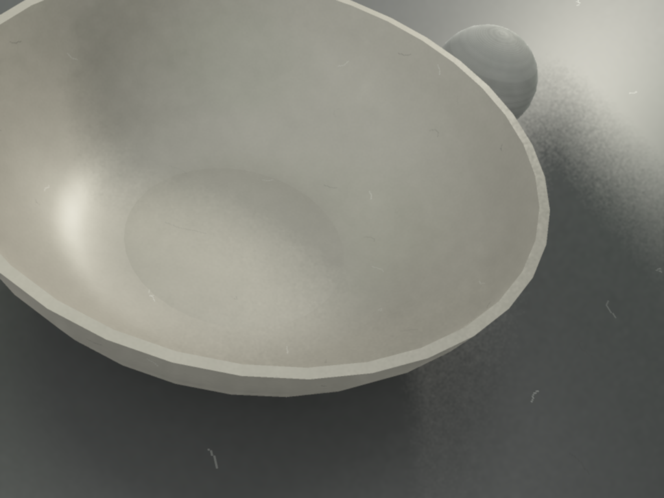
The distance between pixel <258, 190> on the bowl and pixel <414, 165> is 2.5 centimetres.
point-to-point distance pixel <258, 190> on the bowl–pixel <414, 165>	2.5 centimetres
